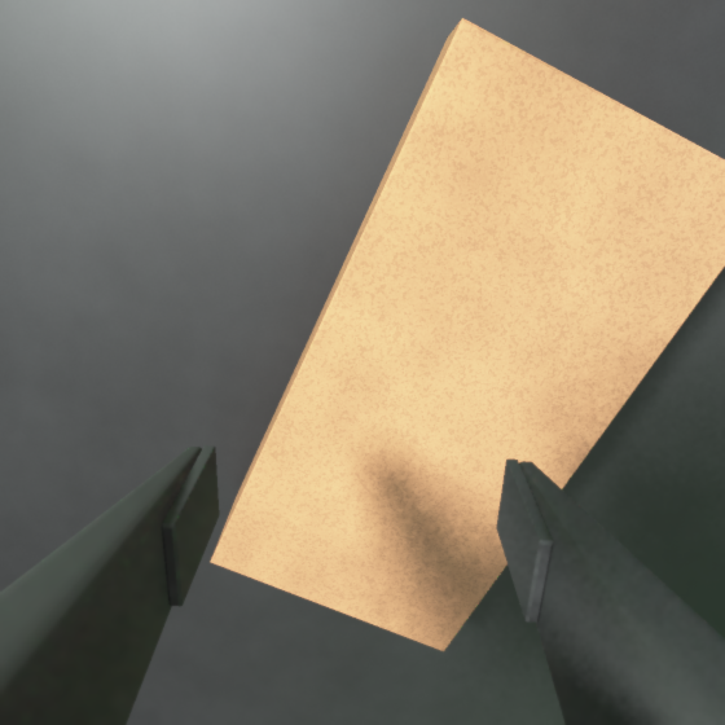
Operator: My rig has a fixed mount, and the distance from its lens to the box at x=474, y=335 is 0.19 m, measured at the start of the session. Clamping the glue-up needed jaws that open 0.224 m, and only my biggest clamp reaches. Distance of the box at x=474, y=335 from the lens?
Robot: 0.19 m from the camera.
